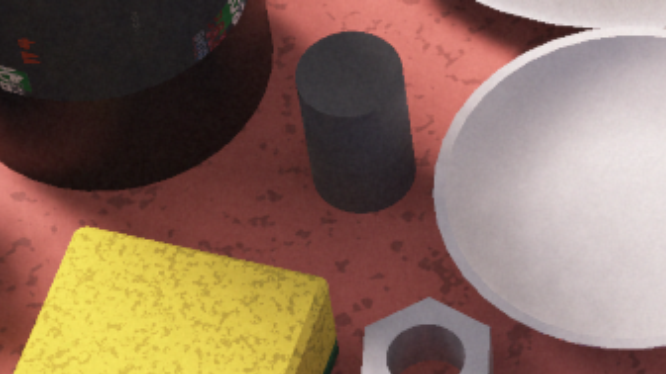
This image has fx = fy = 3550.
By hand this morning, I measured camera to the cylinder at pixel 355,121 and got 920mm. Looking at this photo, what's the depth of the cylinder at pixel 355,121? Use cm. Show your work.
Distance ~ 92.0 cm (as stated)
So the depth is 92.0 cm.
